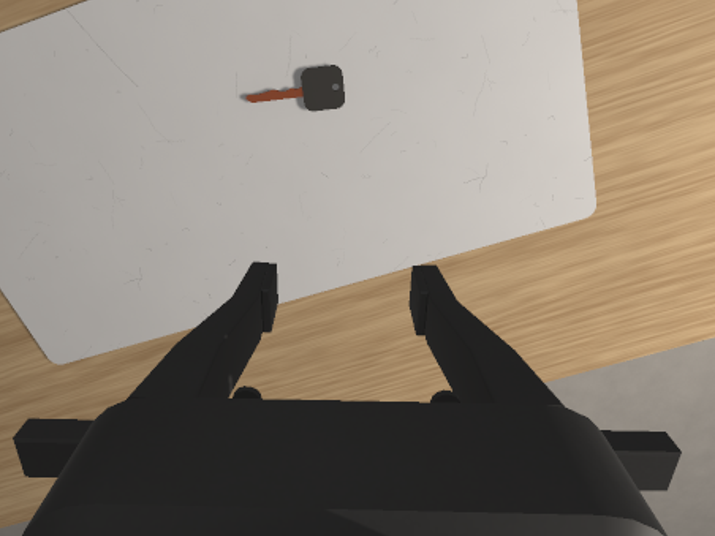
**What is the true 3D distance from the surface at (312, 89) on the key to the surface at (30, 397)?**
about 31.8 cm

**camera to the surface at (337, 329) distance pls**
about 37.2 cm

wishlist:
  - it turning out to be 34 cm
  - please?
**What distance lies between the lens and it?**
about 37.2 cm

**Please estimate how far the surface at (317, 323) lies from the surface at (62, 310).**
about 17.8 cm

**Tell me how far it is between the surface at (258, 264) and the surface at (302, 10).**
about 18.4 cm

